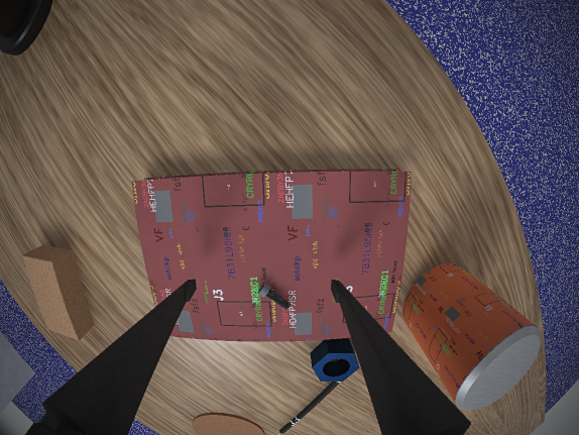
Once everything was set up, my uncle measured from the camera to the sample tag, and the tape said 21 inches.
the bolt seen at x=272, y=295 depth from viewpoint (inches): 7
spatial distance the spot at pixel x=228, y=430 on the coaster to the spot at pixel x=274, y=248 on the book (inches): 11
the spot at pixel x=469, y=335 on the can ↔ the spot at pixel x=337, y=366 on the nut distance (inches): 5
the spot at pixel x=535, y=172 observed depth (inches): 33
